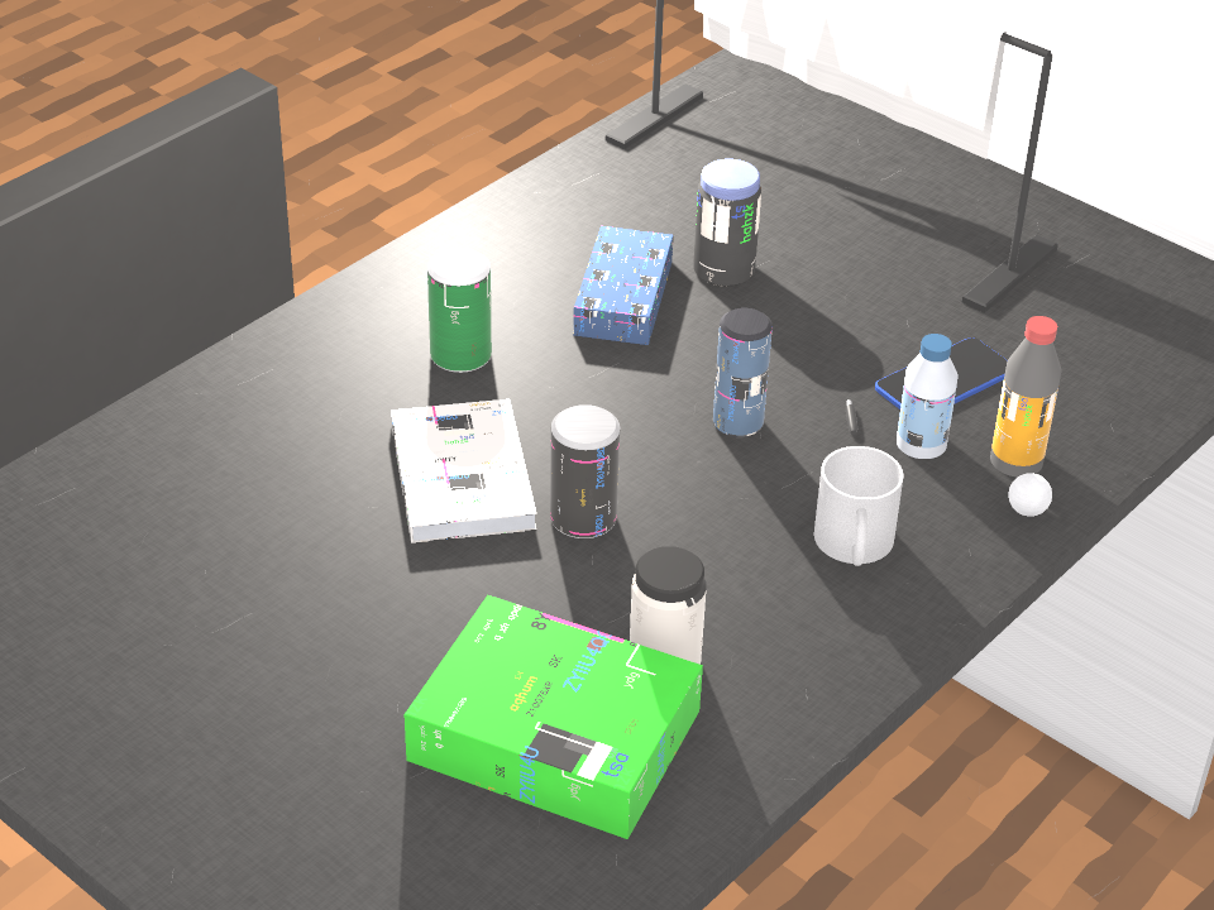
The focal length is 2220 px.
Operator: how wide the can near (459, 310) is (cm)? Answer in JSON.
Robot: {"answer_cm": 6}
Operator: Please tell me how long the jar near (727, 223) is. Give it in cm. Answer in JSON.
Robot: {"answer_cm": 14}
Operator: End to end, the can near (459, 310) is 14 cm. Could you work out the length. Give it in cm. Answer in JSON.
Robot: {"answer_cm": 14}
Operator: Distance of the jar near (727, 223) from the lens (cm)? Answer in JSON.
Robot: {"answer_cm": 257}
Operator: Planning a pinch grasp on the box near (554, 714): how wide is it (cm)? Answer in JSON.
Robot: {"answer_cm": 23}
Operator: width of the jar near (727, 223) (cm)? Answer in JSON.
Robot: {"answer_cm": 7}
